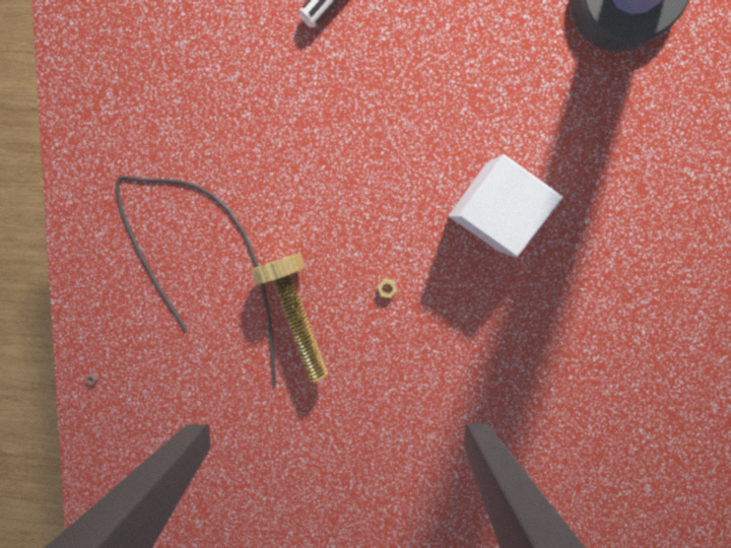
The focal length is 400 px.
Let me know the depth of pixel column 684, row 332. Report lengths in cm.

38 centimetres.

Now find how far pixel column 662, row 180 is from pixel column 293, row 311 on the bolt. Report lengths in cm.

35.6 centimetres.

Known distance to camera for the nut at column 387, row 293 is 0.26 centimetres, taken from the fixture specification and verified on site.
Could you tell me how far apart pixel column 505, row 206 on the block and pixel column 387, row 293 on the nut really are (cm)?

13.5 centimetres.

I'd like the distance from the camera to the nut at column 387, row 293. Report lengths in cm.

I think there's been a mix-up: it looks like 38.6 centimetres, not 0.26 centimetres.

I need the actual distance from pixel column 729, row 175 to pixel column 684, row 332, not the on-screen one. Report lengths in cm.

14.8 centimetres.

